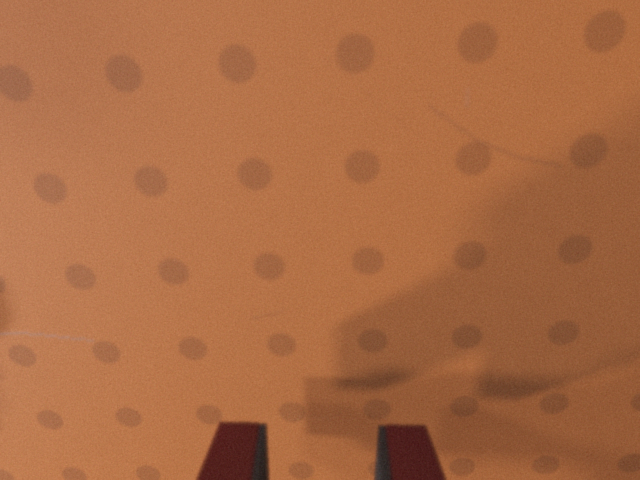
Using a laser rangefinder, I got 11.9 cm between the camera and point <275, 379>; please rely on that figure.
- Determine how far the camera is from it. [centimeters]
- According to the information above, 11.9 cm.
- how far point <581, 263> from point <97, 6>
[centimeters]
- Straight line: 9.3 cm.
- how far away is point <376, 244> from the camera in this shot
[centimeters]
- That's 10.3 cm.
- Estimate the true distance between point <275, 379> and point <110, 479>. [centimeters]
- Straight line: 5.4 cm.
